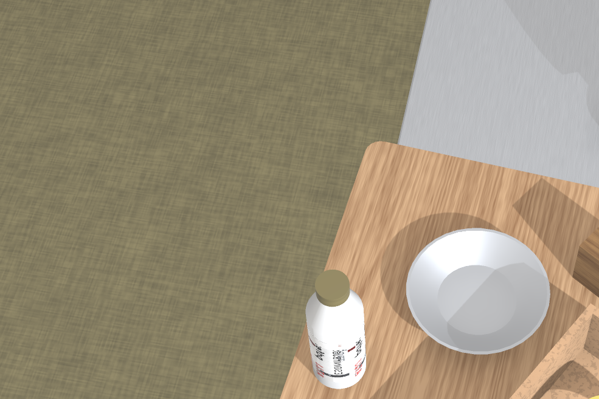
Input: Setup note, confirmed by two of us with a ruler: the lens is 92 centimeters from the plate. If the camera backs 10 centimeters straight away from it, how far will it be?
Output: 102 centimeters
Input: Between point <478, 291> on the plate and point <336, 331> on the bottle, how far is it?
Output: 14.7 centimeters
